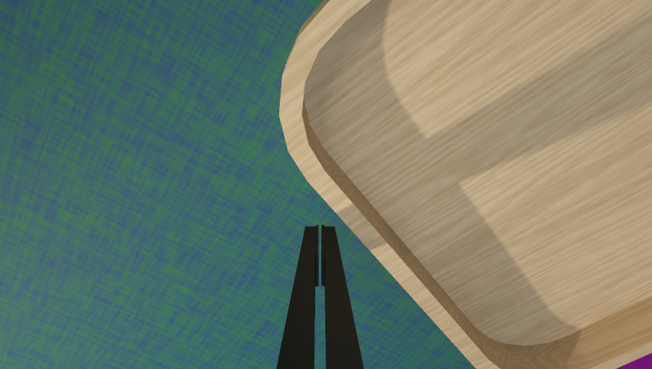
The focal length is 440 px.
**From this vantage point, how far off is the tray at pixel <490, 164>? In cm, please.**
18.9

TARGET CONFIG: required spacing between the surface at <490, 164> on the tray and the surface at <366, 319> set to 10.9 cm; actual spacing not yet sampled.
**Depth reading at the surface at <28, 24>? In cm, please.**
16.4

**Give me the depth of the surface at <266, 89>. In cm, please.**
17.6

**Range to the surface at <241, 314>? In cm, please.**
23.1

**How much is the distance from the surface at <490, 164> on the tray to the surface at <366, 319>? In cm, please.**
10.4

